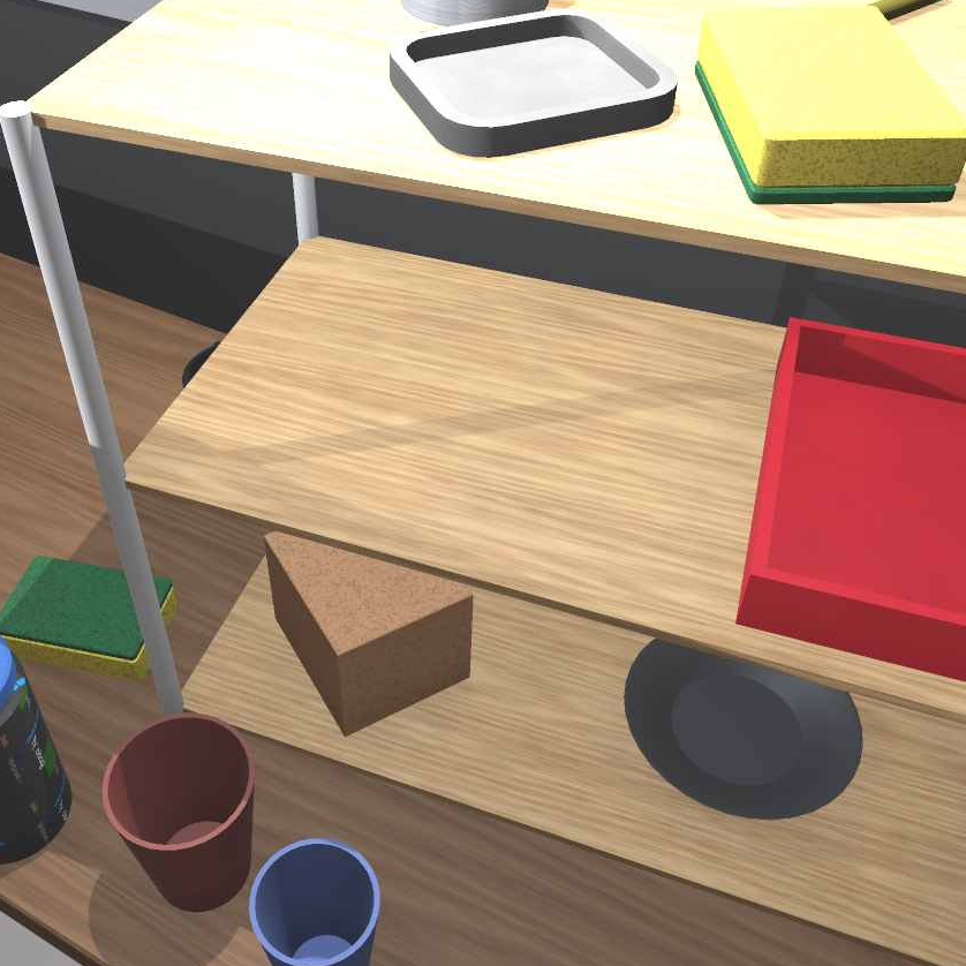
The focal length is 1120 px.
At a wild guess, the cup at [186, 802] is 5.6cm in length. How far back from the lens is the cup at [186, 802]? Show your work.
Physical size ≈ 11.2 cm
Endpoints: (178, 714), (178, 907)
Apparent size = 907 - 714 = 193 px
Depth = focal length * physical size / apparent size = 1120 * 11.2 / 193 = 65.0 cm
